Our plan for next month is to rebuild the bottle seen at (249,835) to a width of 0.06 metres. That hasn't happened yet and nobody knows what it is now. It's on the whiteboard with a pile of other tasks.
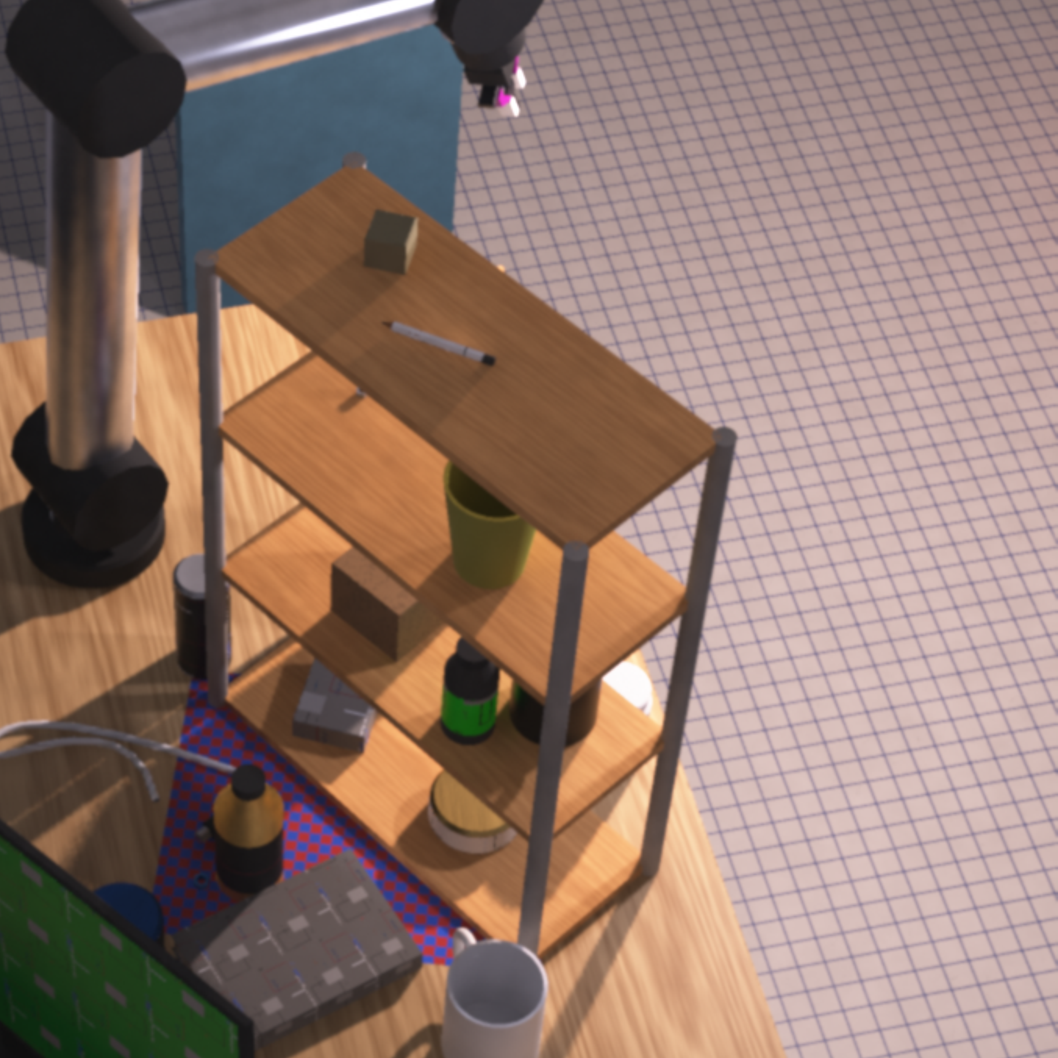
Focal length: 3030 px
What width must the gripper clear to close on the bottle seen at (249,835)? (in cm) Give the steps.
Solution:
Depth ≈ 263.3 cm
Edges: (214, 832), (283, 832)
Apparent size = 283 - 214 = 69 px
True size = depth × apparent size / focal length = 263.3 × 69 / 3030 = 6.0 cm
